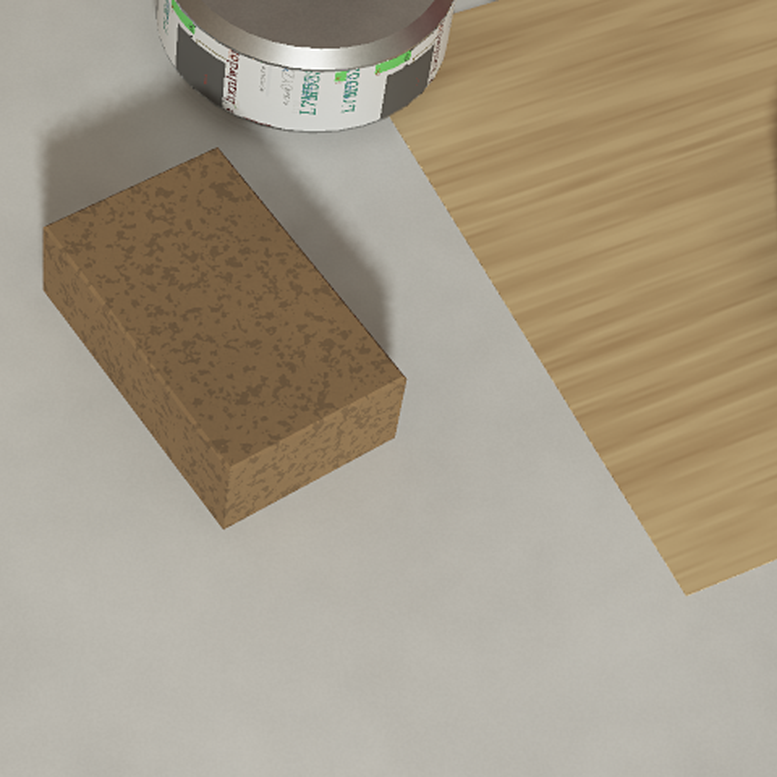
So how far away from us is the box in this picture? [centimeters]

The depth at the box is 63.3cm.

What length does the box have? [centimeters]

Along its longest axis, the box measures 9.2cm.

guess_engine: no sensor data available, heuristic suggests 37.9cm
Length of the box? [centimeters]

The true length of the box, not its pixel size, is 9.2cm.

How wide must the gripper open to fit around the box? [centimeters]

The width of the box is 6cm.

